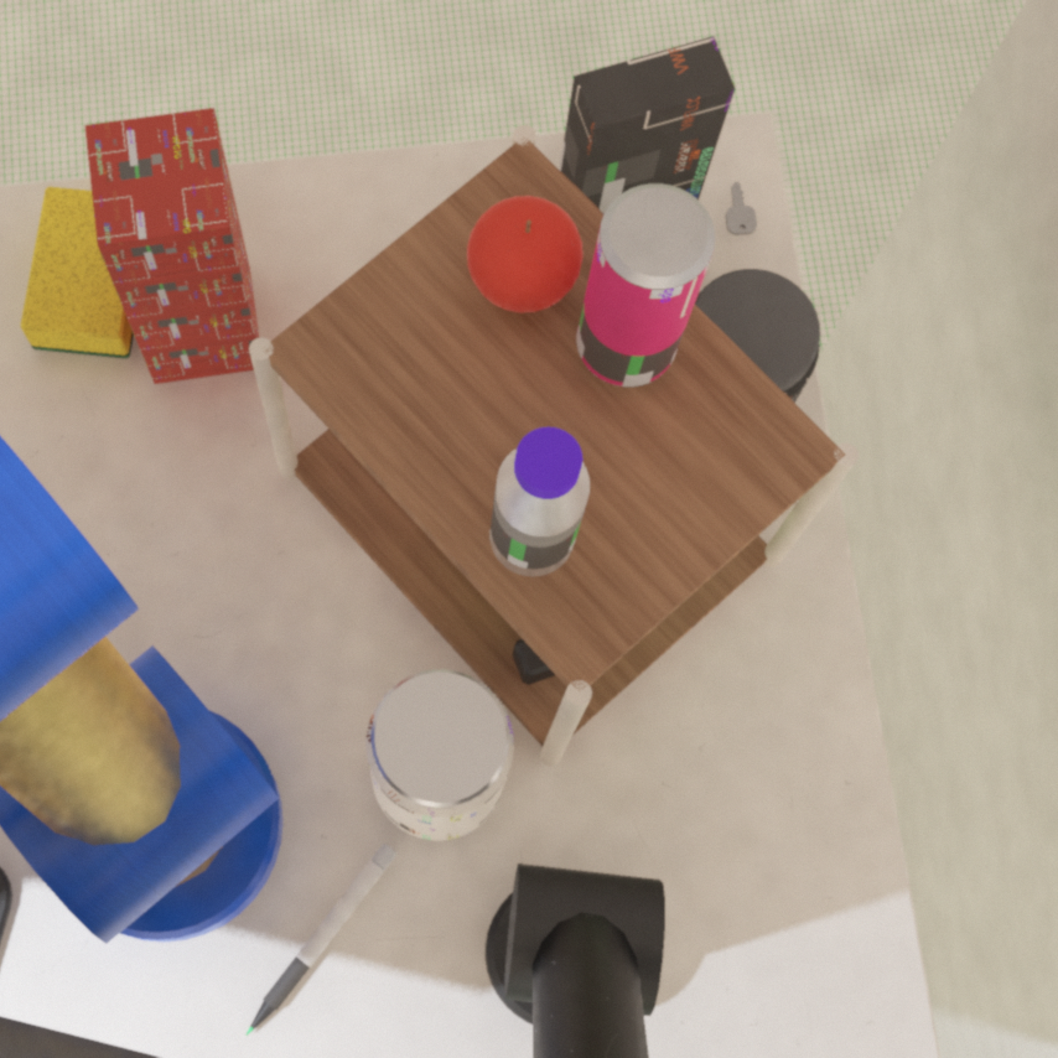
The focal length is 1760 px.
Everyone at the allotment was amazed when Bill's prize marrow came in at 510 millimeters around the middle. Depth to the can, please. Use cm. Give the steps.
Actual size ≈ 5.1 cm
Edge pixels: (591, 268), (694, 302)
Size in pixels = sqrt((694 - 591)^2 + (302 - 268)^2) = 108 px
Depth = focal length * actual size / size in pixels = 1760 * 5.1 / 108 = 83.1 cm
